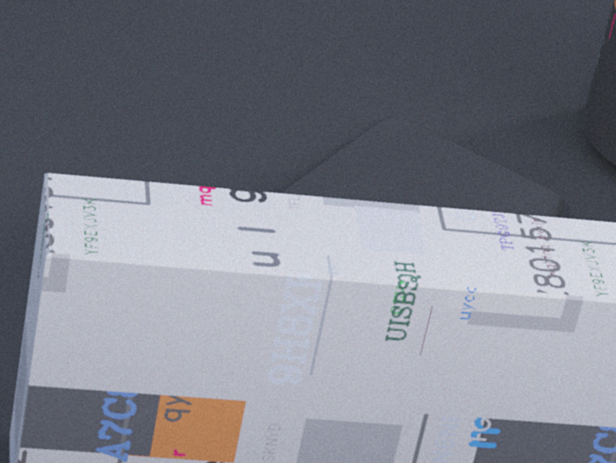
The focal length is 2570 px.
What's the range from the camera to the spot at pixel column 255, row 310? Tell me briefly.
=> It's about 66.6 cm away.
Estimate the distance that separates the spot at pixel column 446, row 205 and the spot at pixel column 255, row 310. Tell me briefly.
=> It's about 19.7 cm.
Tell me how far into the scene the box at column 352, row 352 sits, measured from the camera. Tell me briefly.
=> Estimated at 67.7 cm.
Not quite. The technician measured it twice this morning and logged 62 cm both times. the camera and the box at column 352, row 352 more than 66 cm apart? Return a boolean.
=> false
